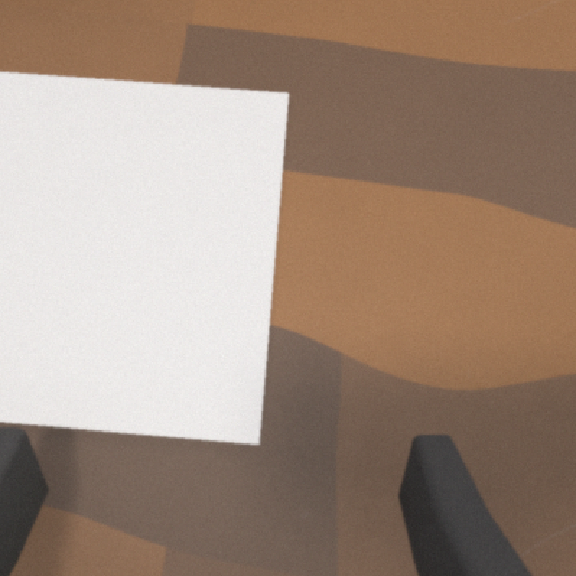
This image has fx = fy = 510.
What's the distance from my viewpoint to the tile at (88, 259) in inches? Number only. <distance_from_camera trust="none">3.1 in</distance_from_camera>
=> 5
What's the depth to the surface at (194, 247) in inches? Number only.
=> 5.1
